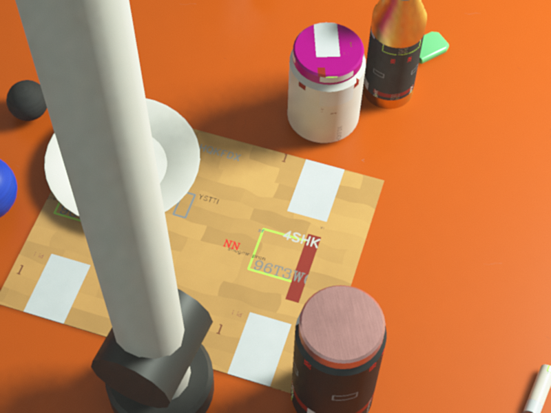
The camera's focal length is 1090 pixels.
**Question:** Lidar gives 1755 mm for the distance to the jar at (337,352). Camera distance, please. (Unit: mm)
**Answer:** 1755

